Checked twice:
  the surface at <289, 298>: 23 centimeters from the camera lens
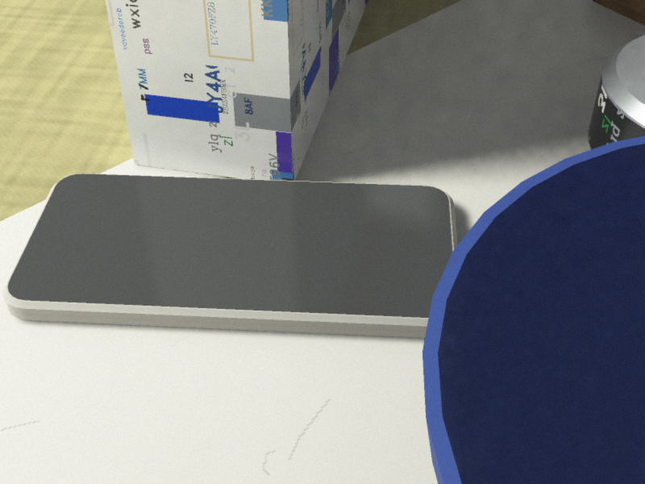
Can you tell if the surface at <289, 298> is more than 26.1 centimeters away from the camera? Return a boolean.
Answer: false
